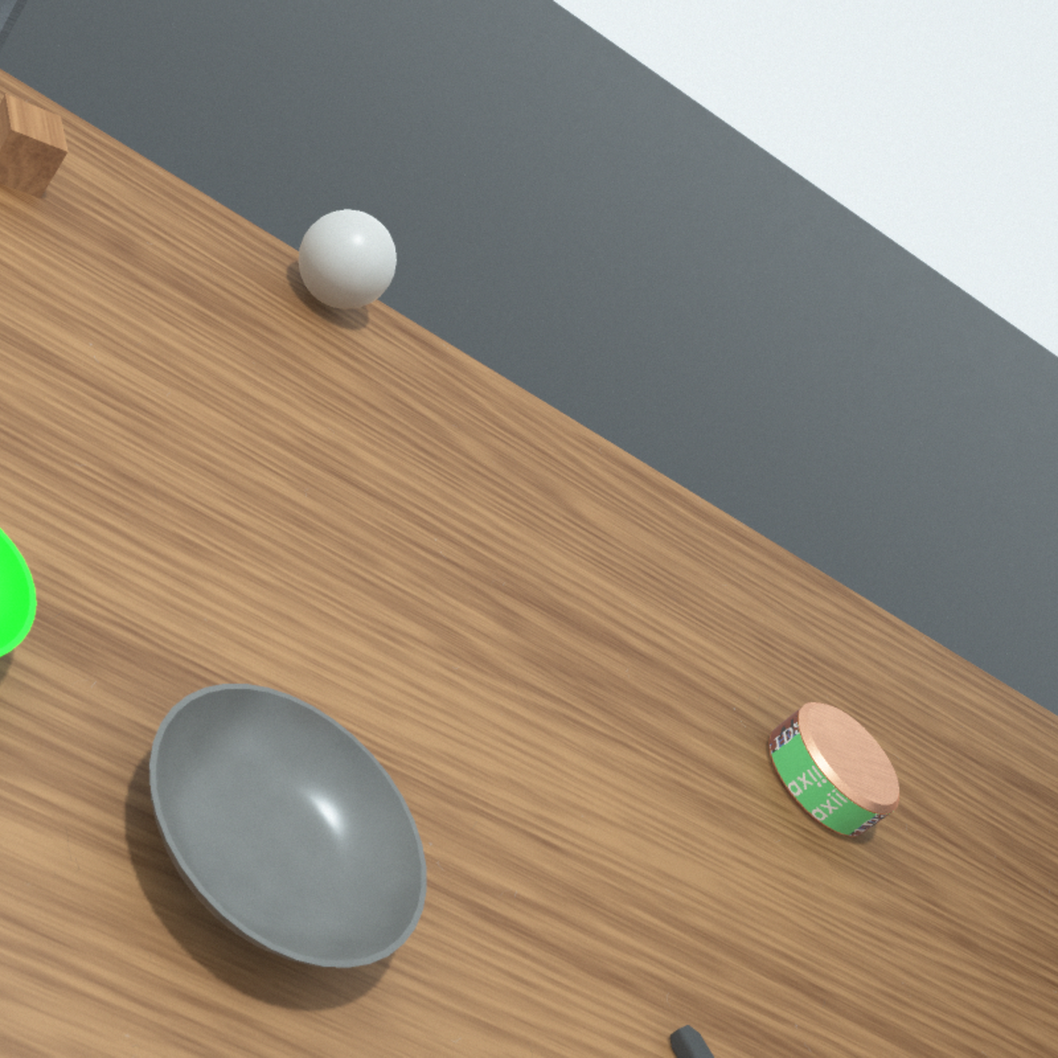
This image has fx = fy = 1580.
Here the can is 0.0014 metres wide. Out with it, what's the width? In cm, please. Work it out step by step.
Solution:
0.0014 metres can't be right, so I'll go by the picture.
Distance: about 99.6 cm
Opposite edges: (792, 715), (875, 825)
Apparent span = sqrt((875 - 792)^2 + (825 - 715)^2) = 138 px
True span = distance * apparent span / focal length = 99.6 * 138 / 1580 = 8.7 cm
